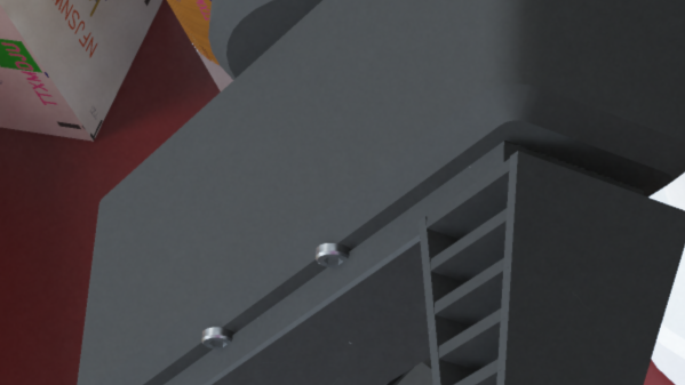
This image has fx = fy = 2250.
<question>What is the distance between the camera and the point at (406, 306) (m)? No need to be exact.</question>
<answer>About 0.31 m.</answer>
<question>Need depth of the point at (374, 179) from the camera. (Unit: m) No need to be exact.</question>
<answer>About 0.29 m.</answer>
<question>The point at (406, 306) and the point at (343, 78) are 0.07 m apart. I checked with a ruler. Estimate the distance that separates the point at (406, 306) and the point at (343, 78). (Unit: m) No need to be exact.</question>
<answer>0.07 m.</answer>
